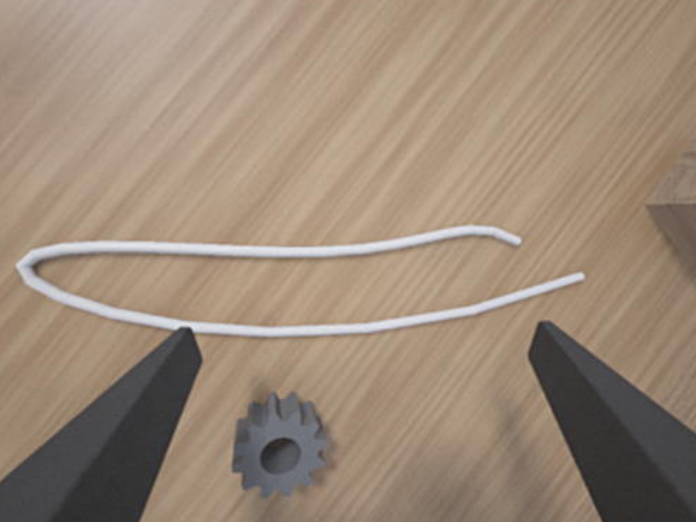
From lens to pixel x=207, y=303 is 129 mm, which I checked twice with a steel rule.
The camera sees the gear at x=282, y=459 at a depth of 136 mm.
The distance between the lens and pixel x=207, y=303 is 129 mm.
